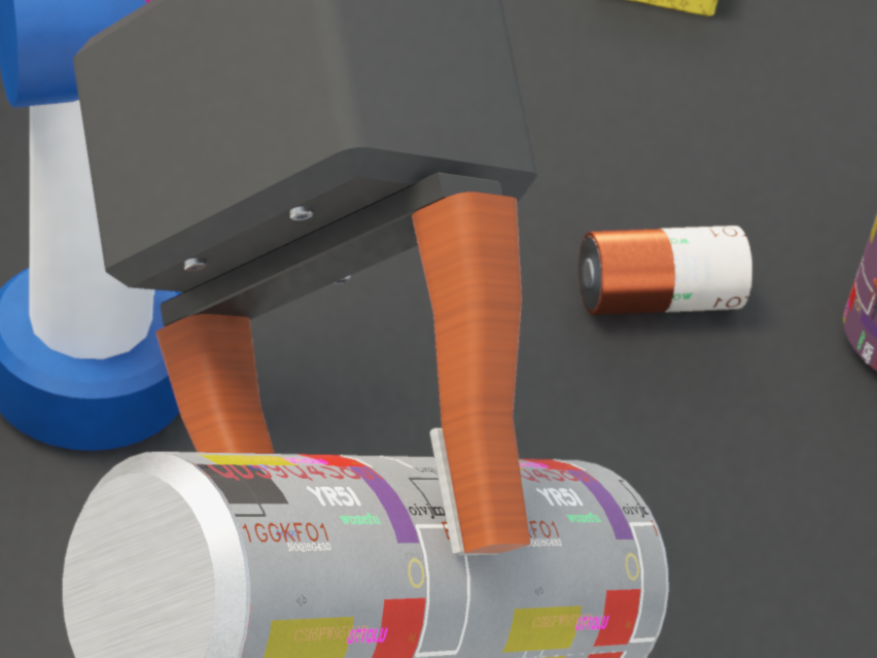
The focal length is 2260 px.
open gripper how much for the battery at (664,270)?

1.3 inches

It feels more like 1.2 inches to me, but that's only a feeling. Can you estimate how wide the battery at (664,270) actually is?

1.3 inches

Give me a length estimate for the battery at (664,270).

2.6 inches

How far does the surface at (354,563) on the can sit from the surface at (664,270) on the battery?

18.9 inches

